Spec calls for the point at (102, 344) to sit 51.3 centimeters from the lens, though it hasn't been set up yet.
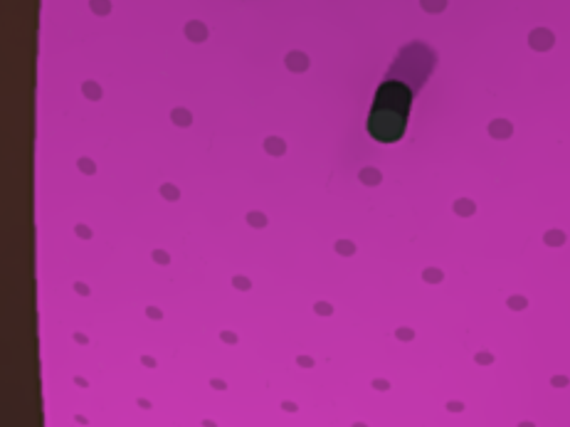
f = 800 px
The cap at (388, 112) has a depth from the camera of 36.8 centimeters.
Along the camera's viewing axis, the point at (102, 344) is 57.2 centimeters out.
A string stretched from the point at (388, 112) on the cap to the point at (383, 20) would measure 4.5 centimeters.
